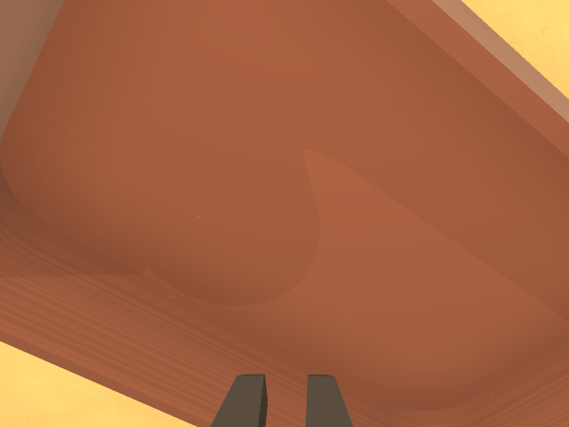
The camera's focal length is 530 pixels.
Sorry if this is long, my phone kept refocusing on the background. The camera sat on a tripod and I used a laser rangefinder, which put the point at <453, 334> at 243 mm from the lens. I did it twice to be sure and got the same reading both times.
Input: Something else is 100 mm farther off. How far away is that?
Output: 343 mm
